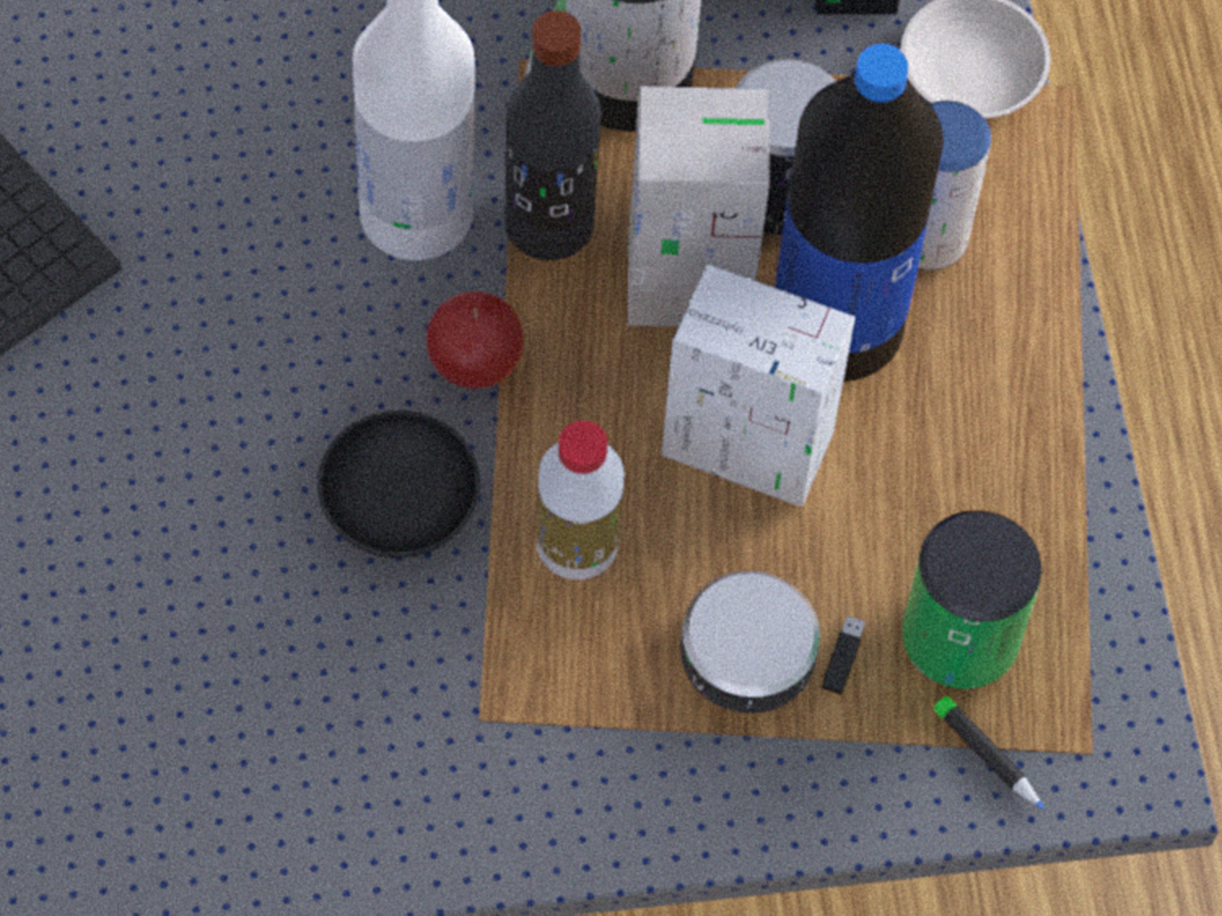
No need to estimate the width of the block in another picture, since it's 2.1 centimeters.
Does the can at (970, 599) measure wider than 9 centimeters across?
No.
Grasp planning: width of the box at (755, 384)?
11 centimeters.
